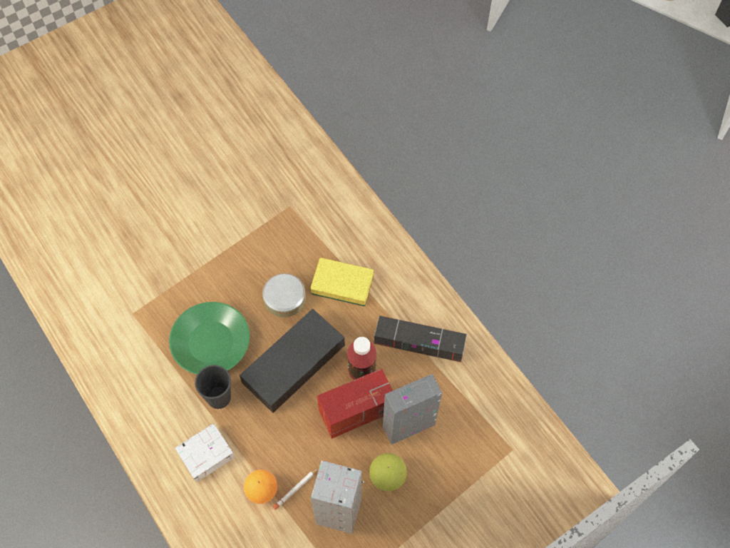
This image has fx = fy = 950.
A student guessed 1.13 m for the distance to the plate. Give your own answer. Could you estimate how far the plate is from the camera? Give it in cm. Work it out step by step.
Actual size ≈ 15.6 cm
Edges: (169, 342), (249, 331)
Size in the image = sqrt((249 - 169)^2 + (342 - 331)^2) = 81 px
Depth = focal length * actual size / size in the image = 950 * 15.6 / 81 = 183.0 cm
